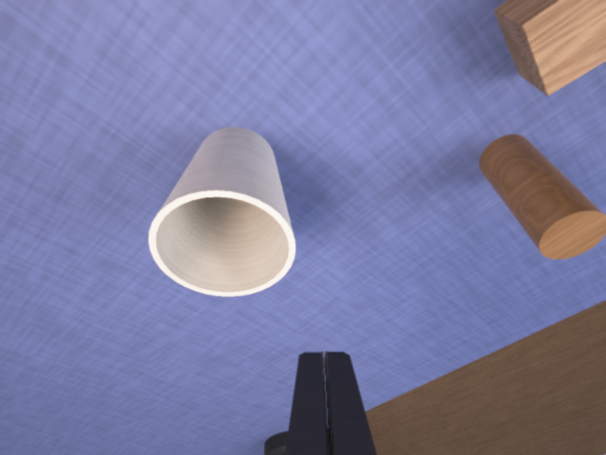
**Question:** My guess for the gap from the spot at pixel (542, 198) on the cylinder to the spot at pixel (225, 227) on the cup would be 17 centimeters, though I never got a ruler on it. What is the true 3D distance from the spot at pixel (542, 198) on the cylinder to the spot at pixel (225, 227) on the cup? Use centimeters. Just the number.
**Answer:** 16.8

